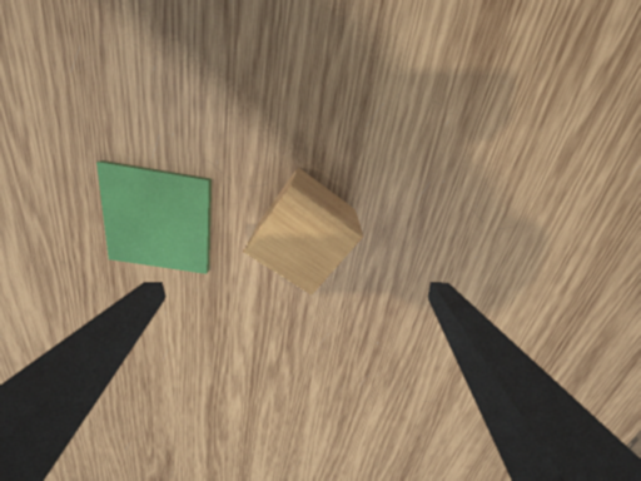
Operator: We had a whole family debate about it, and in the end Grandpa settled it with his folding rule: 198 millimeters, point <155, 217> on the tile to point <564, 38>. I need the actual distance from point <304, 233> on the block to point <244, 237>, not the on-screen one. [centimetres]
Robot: About 5.2 cm
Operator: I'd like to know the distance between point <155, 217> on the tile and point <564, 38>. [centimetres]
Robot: 19.8 cm
